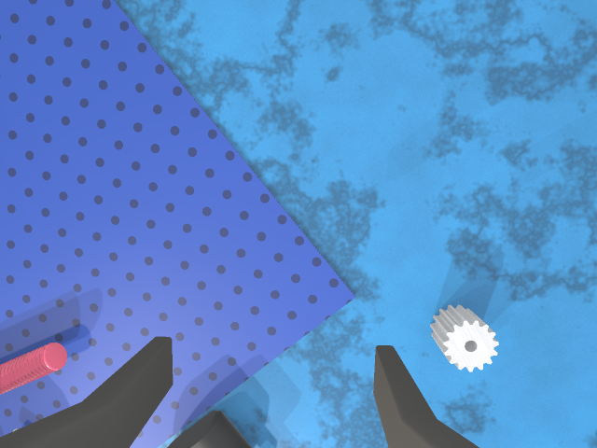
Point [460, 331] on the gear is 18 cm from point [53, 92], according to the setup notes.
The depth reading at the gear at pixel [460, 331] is 13 cm.
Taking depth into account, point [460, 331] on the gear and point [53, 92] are 18 cm apart.
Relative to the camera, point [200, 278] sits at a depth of 15 cm.
